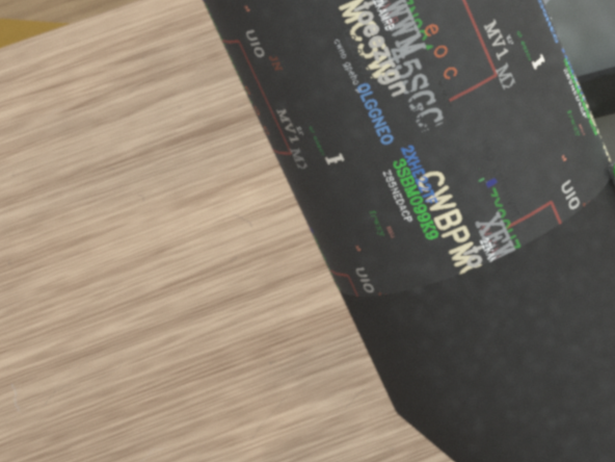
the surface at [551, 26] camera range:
0.525 m.
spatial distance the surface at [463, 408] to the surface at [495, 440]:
0.012 m.
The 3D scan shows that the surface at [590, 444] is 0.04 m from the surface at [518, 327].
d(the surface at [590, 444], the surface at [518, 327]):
0.04 m.
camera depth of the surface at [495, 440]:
0.534 m.
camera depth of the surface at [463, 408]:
0.53 m.
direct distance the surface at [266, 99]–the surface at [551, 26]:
0.072 m.
